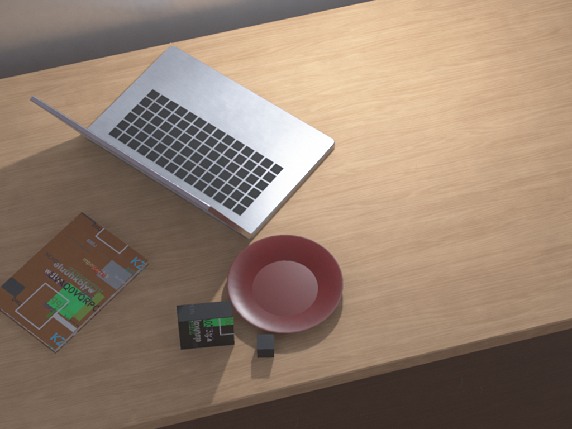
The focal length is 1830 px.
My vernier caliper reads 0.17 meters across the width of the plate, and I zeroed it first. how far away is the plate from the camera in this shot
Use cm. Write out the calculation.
Real size ≈ 17.0 cm (from the question)
Edge pixels: (227, 284), (343, 284)
Size in pixels = 343 - 227 = 116 px
Depth = focal length * real size / size in pixels = 1830 * 17.0 / 116 = 268.2 cm
